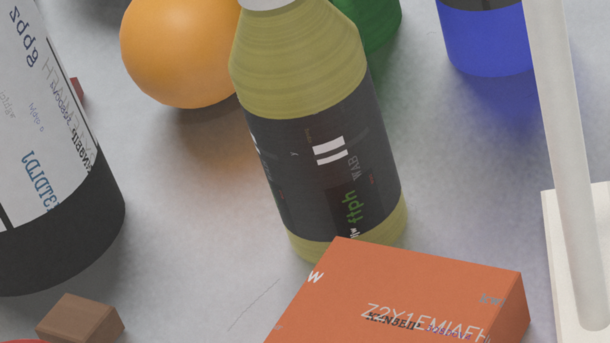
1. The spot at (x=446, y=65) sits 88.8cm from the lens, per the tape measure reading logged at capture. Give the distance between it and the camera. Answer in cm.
88.8cm
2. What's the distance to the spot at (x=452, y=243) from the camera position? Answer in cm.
75.1cm
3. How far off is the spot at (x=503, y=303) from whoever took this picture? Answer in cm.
65.2cm
